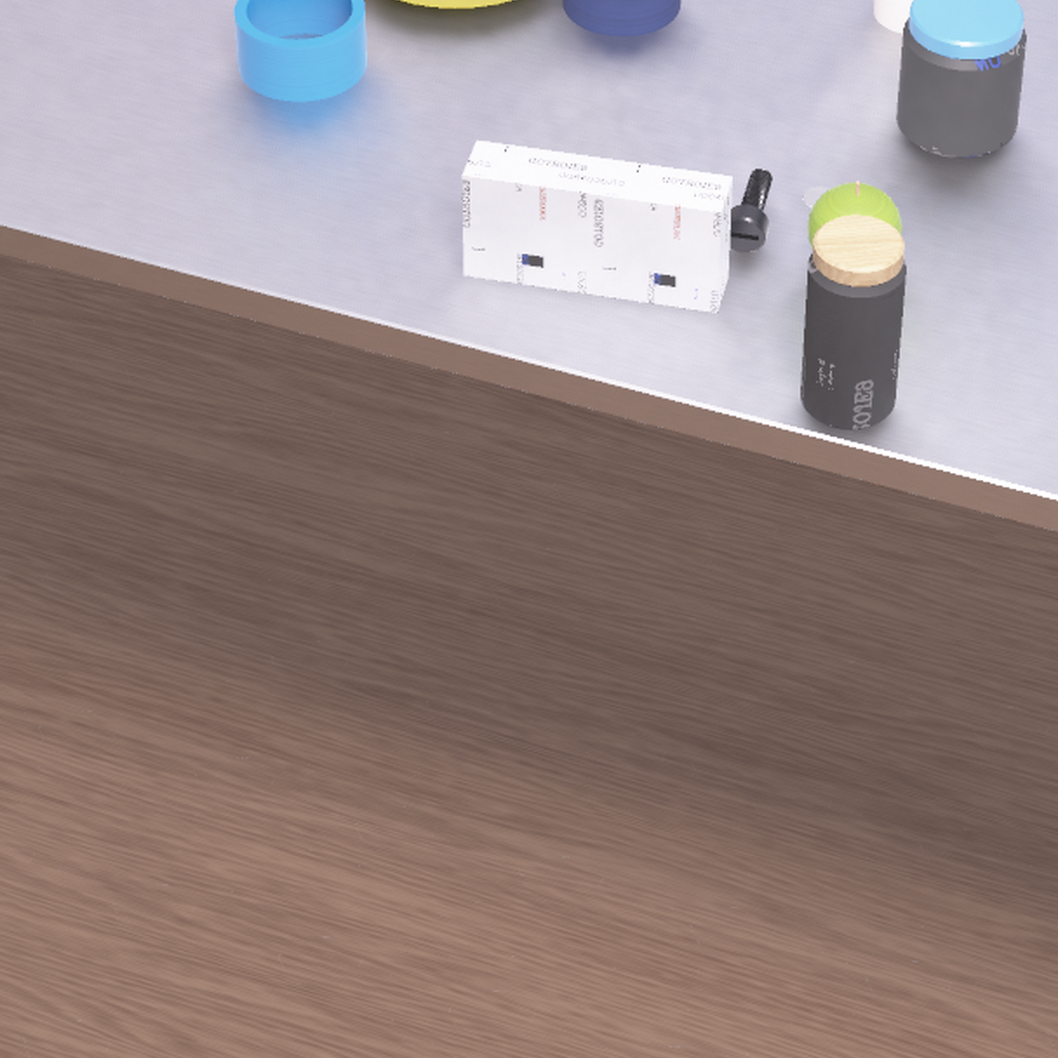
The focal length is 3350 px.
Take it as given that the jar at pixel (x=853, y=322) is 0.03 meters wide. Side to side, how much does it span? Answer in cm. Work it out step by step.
Real span: about 3.0 cm (from the question)
Answer: 3.0 cm
